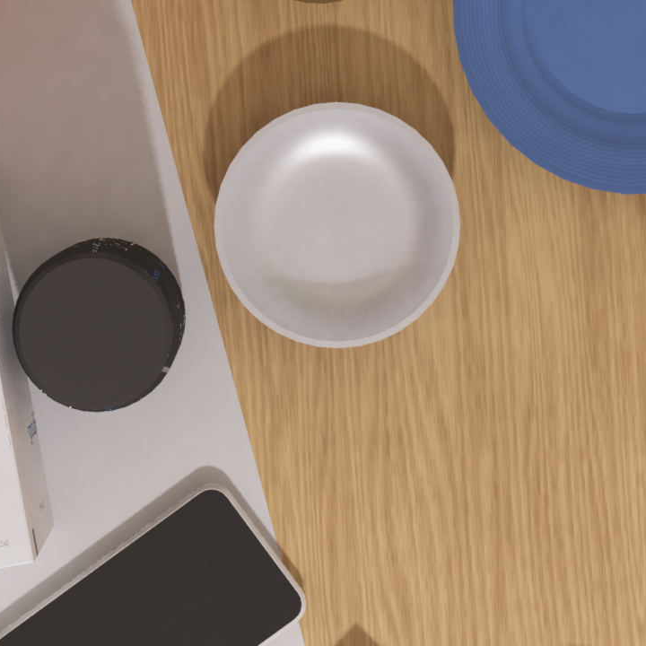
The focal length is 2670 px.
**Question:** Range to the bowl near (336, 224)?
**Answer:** 119.9cm

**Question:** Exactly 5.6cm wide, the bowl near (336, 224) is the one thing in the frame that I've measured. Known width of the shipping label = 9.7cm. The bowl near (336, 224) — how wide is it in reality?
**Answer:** 5.6cm

